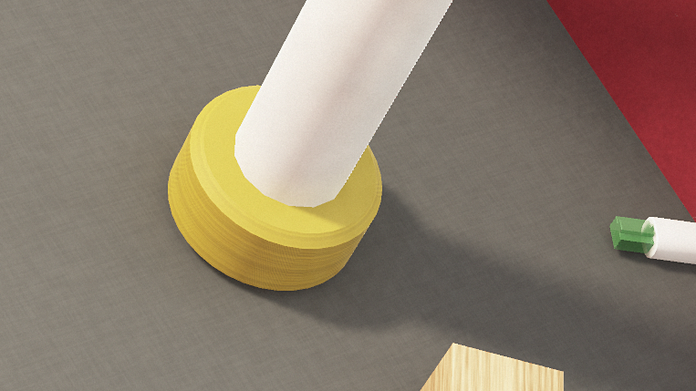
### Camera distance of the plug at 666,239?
Roughly 107.7 centimetres

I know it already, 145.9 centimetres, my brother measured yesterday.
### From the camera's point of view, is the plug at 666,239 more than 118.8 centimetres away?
Yes

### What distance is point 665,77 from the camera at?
Roughly 149.4 centimetres

